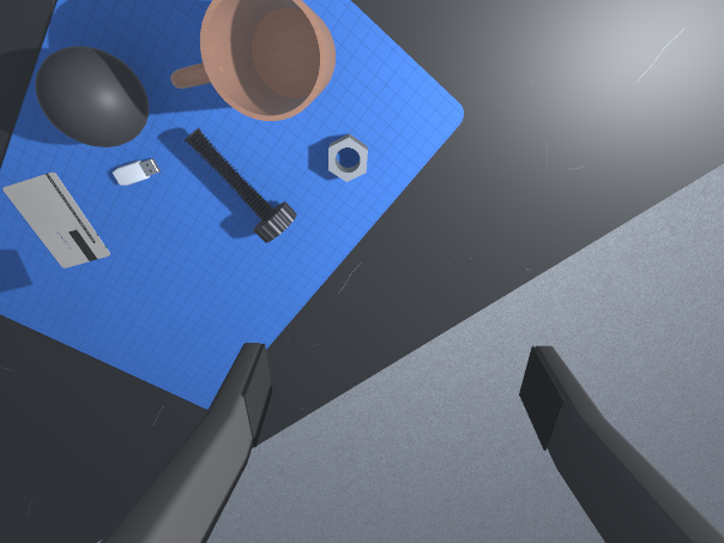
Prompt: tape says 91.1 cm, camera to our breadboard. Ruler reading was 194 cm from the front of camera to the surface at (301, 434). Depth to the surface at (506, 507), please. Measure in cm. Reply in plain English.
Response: That's 228.2 cm.

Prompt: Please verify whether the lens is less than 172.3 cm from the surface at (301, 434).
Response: No

